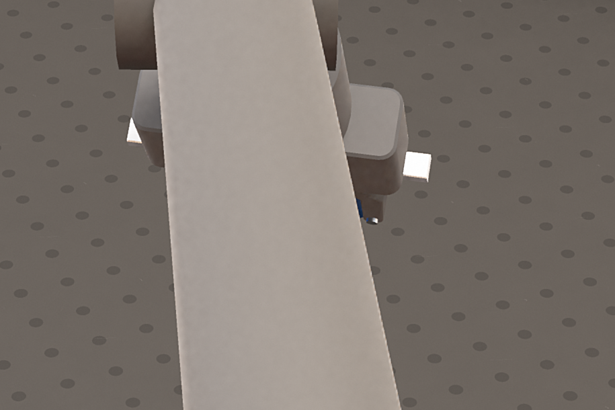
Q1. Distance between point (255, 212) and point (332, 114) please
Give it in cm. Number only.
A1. 8.3

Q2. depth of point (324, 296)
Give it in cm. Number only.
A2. 58.9

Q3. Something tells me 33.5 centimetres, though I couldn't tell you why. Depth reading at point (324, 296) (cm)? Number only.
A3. 58.9

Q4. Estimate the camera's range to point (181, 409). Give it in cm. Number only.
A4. 252.9

